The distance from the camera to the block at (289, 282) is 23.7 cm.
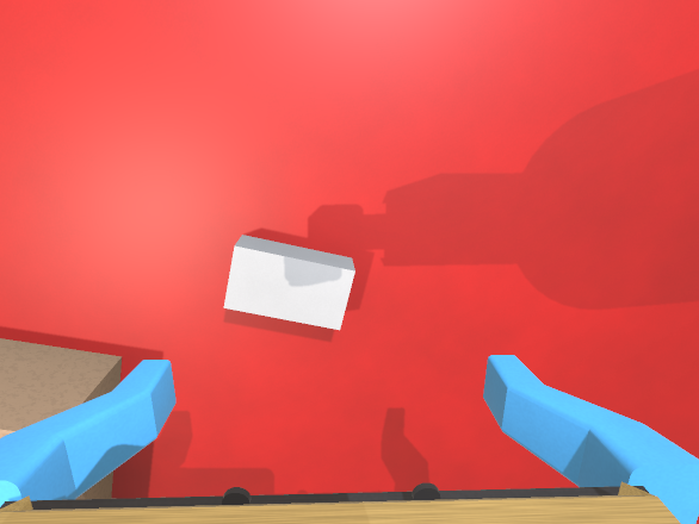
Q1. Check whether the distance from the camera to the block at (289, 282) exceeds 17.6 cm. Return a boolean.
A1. true

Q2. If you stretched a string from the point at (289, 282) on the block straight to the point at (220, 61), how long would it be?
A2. 12.3 cm

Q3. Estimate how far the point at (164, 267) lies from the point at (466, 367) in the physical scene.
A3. 20.4 cm

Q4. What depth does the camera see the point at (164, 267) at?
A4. 25.5 cm

